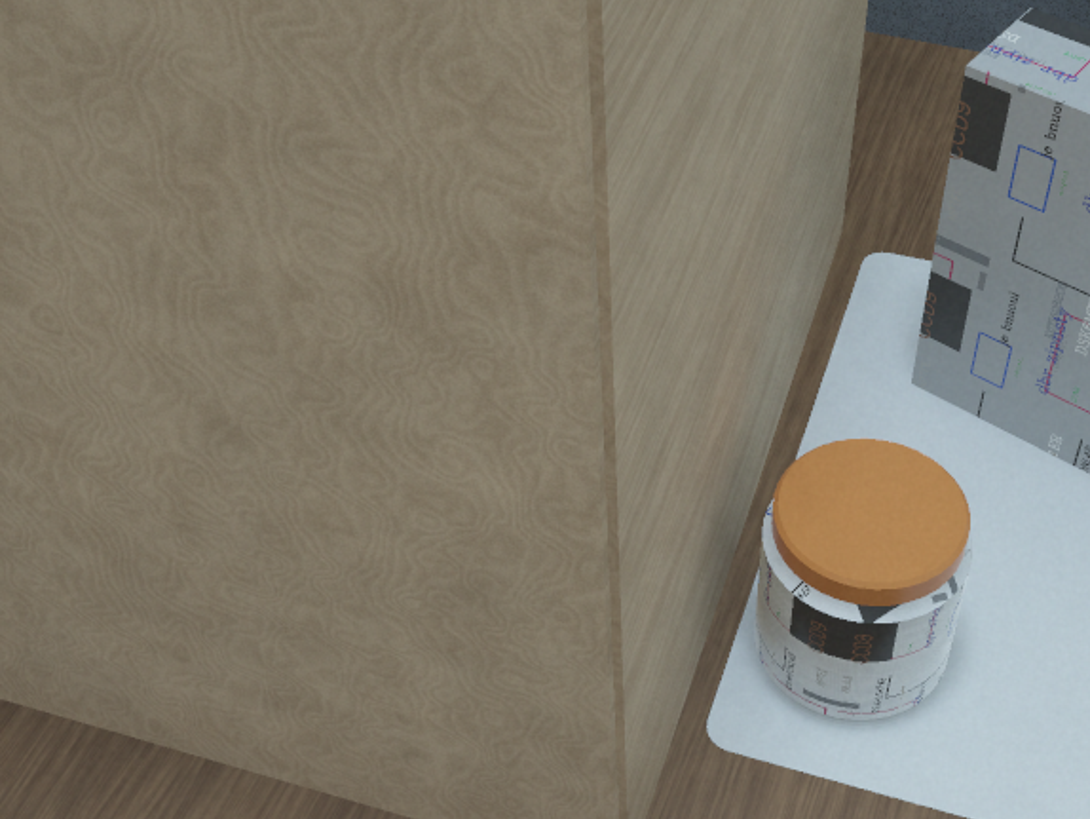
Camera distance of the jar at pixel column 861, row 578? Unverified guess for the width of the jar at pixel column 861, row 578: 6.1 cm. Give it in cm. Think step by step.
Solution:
Physical size ≈ 8.3 cm
Edge pixels: (761, 570), (963, 587)
Apparent size = √((963 − 761)² + (587 − 570)²) = 203 px
Focal length ≈ 1520 px
Distance from the camera = focal length × physical size ÷ apparent size = 1520 × 8.3 ÷ 203 = 62.1 cm
